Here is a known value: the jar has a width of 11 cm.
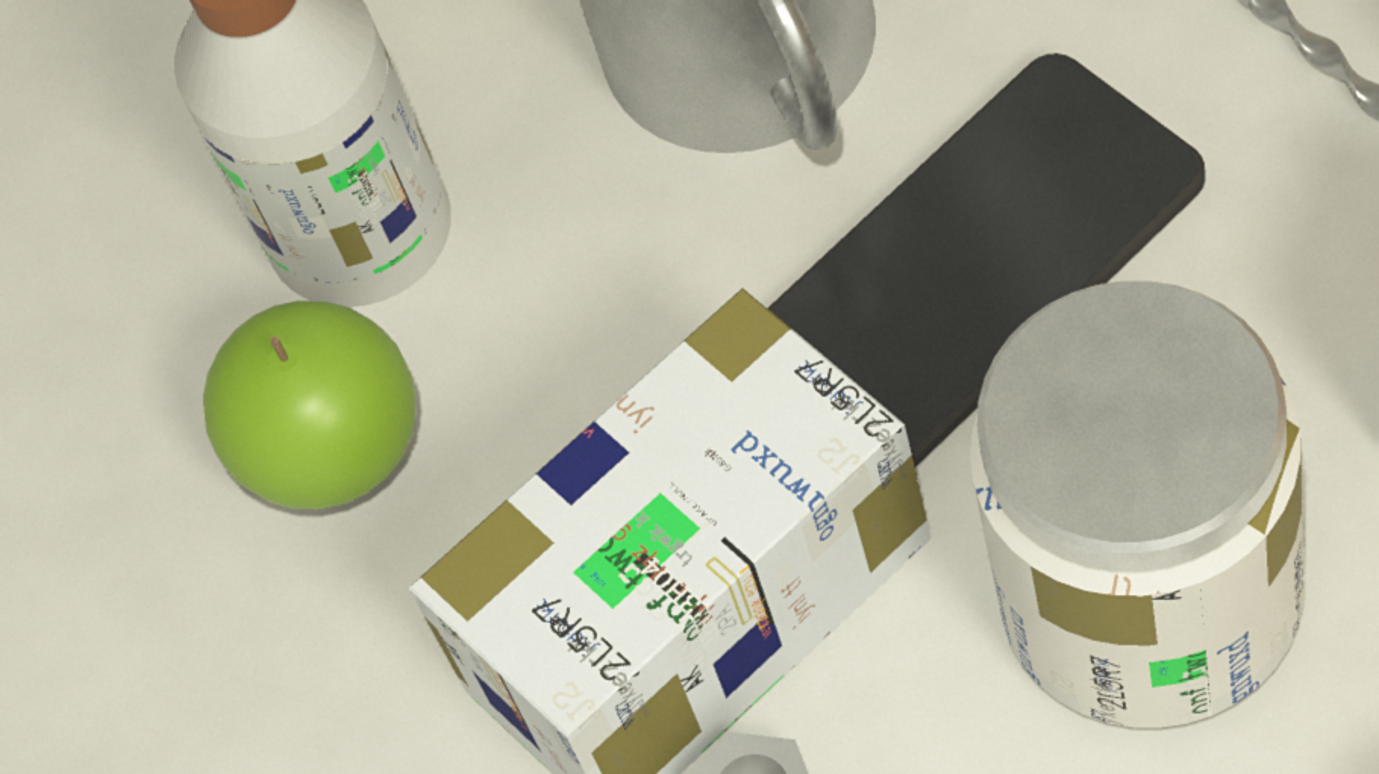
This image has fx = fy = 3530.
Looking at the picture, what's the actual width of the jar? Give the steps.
Actual size = 11.0 cm (given)
Answer: 11.0 cm
